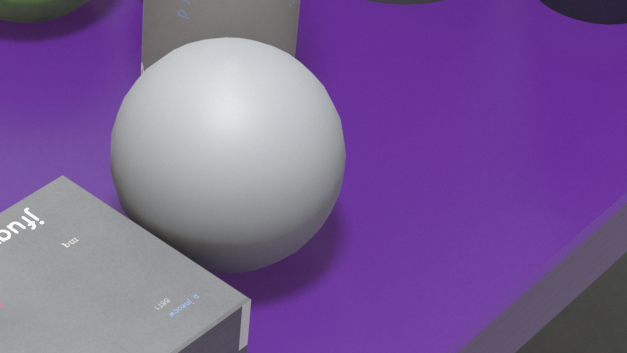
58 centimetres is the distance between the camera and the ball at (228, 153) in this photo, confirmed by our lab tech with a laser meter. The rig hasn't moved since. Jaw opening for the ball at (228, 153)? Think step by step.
Depth ≈ 58.0 cm (as stated)
Edge pixels: (132, 86), (328, 215)
Apparent size = √((328 - 132)² + (215 - 86)²) = 235 px
Focal length ≈ 1910 px
Physical size = depth × apparent size / focal length = 58.0 × 235 / 1910 = 7.1 cm
